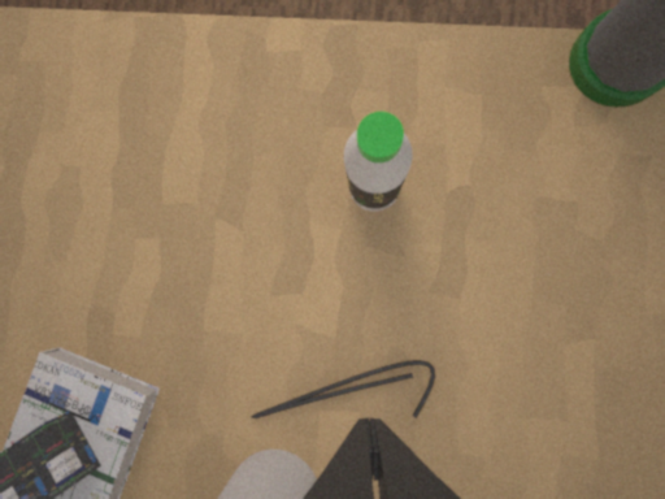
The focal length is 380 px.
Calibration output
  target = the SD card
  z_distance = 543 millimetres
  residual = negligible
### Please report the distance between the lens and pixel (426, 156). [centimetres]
38.3 centimetres.

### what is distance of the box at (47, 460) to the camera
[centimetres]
33.6 centimetres.

